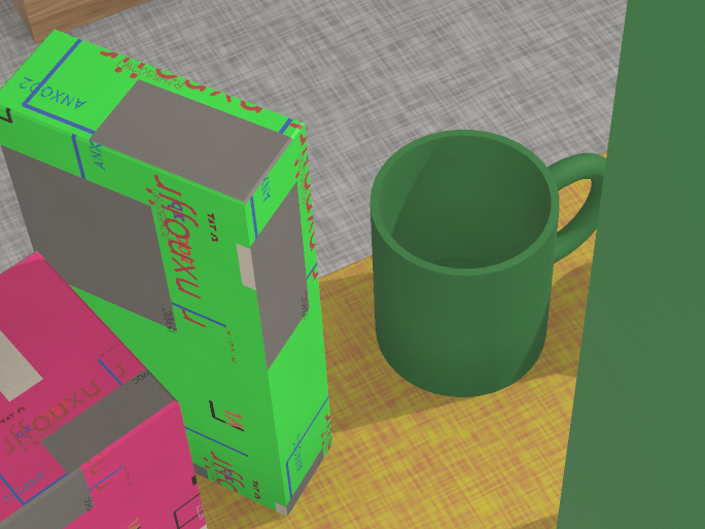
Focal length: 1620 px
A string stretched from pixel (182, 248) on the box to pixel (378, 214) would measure 11.3 cm.
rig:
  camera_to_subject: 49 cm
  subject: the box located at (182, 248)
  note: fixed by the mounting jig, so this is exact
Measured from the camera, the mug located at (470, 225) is 64.8 cm away.
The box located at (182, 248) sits 49 cm from the camera.
